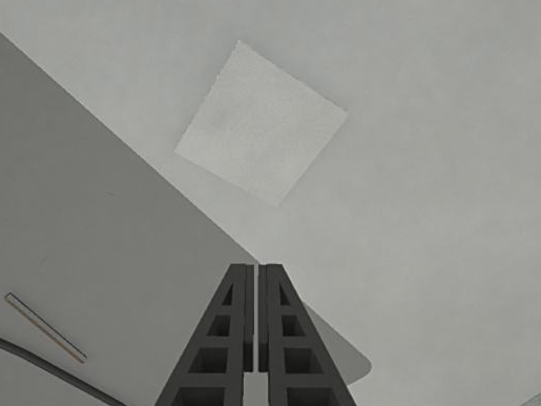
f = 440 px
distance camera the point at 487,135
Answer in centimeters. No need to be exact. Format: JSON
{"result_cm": 22}
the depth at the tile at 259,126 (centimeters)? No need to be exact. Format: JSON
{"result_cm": 21}
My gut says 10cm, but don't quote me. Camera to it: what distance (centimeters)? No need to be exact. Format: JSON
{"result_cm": 21}
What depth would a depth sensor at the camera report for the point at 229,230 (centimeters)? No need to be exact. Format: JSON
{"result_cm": 24}
